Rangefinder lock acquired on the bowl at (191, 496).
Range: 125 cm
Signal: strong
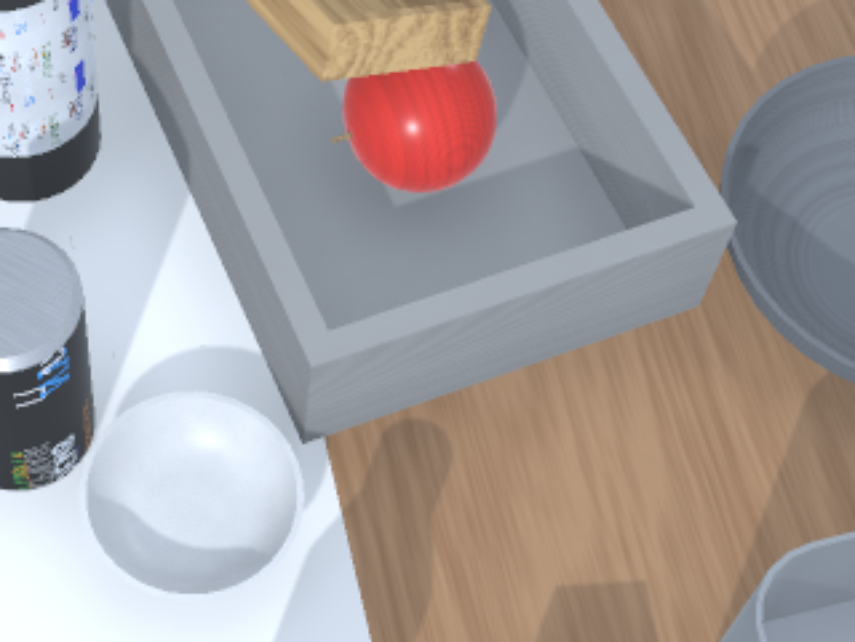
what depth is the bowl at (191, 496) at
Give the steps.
Depth ~ 125.0 cm (given)
There's nothing to calculate: the depth is 125.0 cm.
